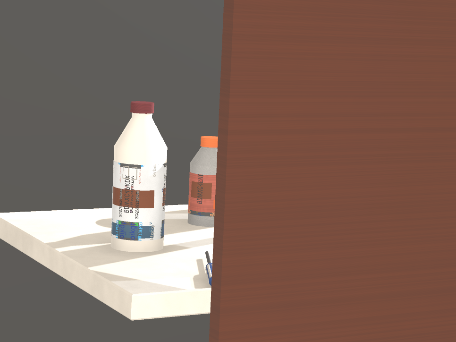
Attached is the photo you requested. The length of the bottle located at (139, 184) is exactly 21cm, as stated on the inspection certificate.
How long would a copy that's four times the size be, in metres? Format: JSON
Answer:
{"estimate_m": 0.84}
